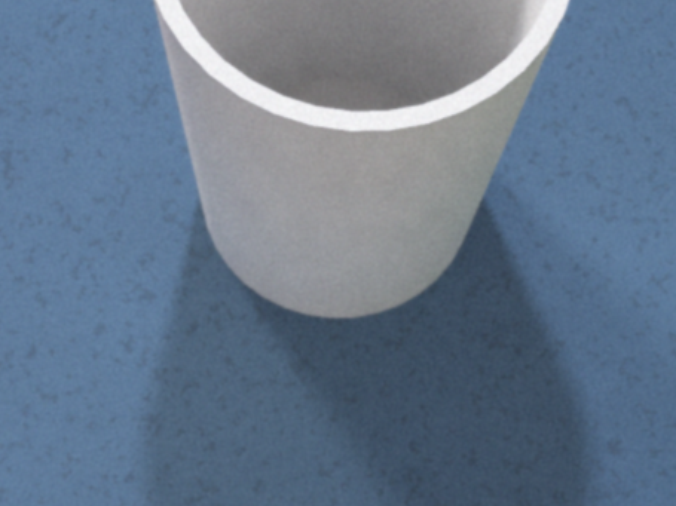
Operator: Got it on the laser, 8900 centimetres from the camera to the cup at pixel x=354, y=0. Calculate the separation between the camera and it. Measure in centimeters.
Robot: That 8900 centimetres doesn't fit this picture. I'd estimate 70.1 centimetres.
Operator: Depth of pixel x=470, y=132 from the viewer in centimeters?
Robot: I'd say 63.4 centimetres.
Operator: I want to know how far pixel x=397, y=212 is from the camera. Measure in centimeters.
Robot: It's roughly 65.8 centimetres from the lens.
